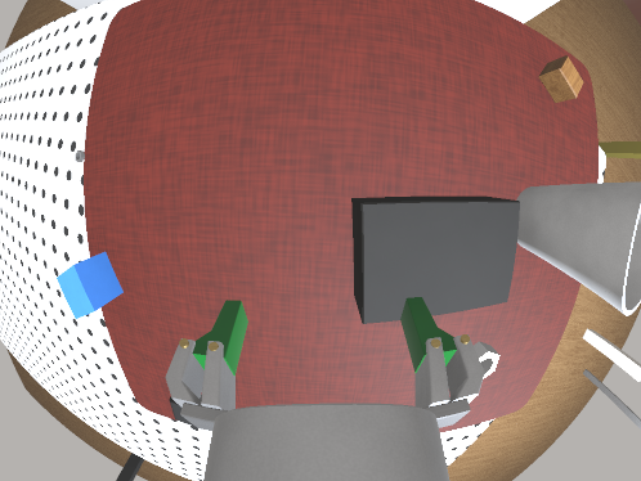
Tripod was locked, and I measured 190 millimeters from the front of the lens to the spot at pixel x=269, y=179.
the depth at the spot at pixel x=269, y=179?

It's 190 millimeters, as stated.

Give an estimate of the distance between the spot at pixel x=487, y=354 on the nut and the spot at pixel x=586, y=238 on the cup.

Straight line: 159 millimeters.

